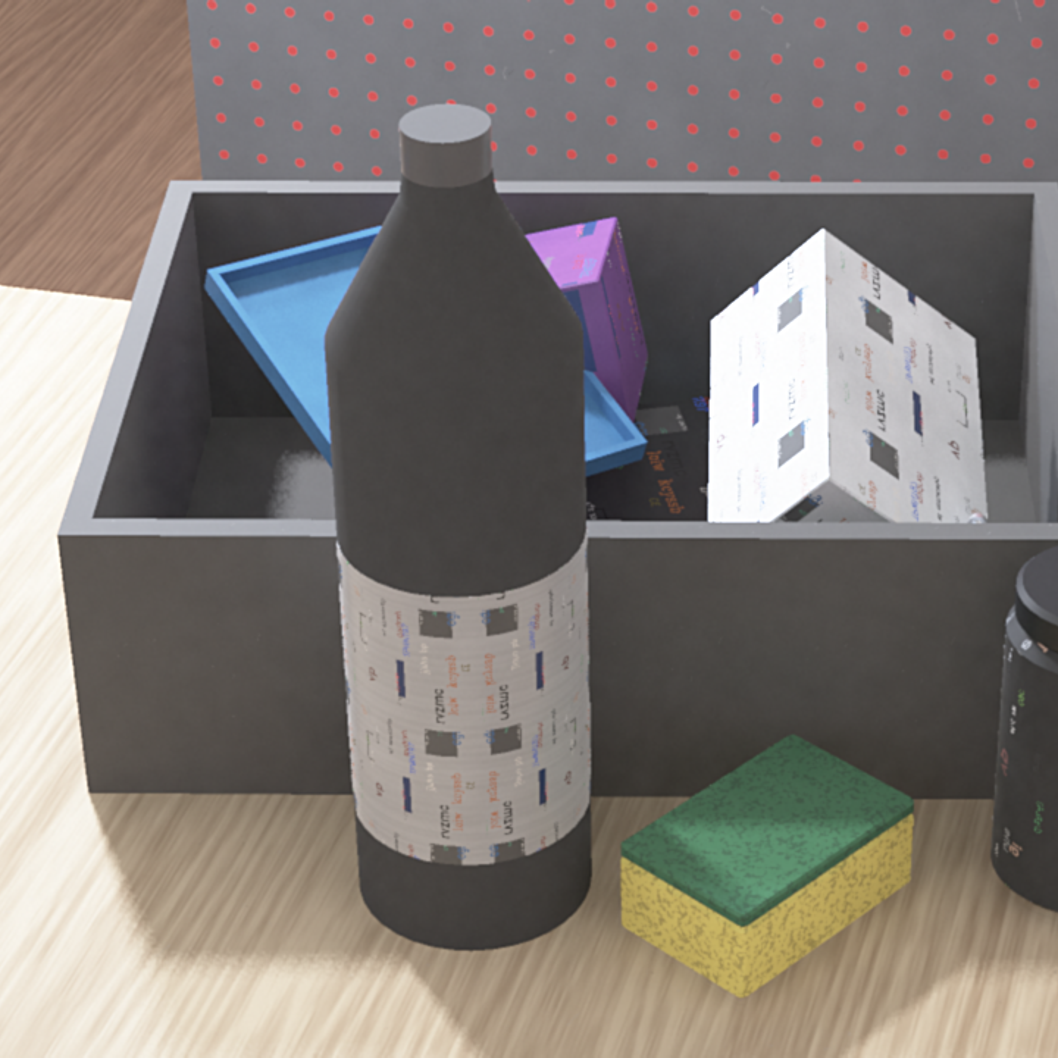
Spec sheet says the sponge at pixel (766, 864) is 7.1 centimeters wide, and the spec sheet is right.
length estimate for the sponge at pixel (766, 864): 10.5 centimeters
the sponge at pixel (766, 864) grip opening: 7.1 centimeters
